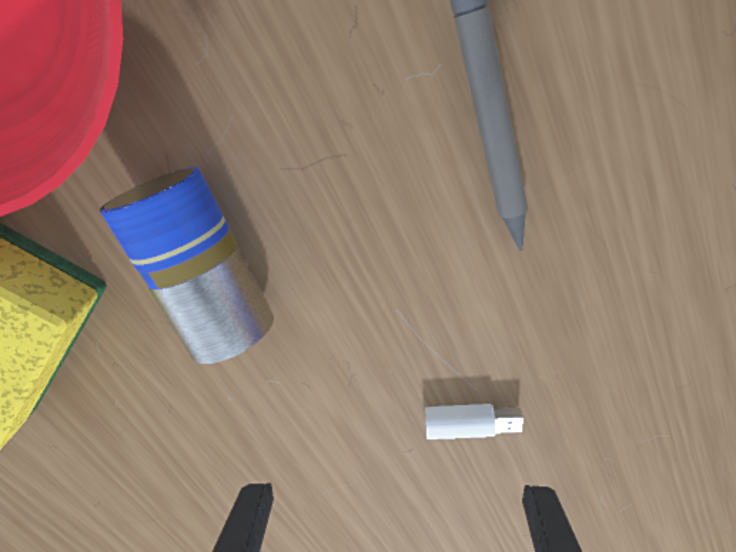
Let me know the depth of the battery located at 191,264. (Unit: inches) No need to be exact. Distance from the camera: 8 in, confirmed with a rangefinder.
8 in
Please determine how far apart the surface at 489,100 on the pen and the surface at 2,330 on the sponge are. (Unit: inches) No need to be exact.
~9 in
